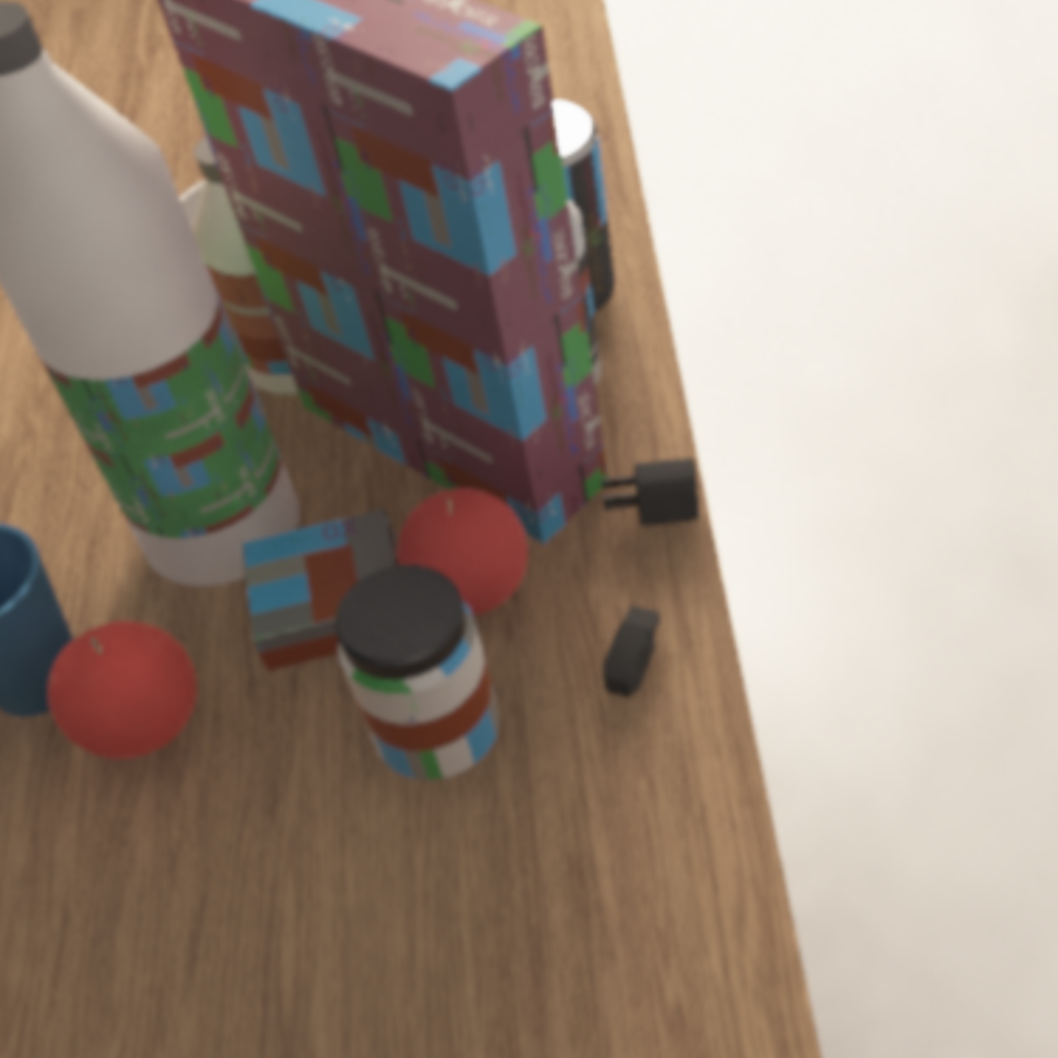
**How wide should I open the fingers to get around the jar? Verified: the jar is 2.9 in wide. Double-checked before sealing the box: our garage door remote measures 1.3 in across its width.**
2.9 in

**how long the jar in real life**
around 5.2 in

